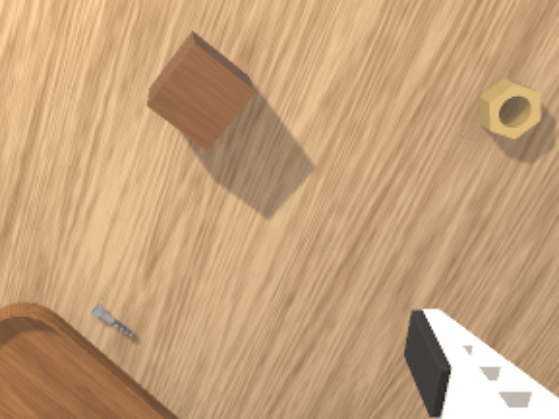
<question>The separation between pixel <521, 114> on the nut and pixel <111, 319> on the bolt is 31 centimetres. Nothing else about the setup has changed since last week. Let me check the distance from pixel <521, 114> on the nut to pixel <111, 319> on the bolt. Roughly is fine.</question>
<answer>31 centimetres</answer>
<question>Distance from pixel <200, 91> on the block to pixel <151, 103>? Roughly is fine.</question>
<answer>about 3 centimetres</answer>
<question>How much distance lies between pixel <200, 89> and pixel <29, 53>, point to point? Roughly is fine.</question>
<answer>about 11 centimetres</answer>
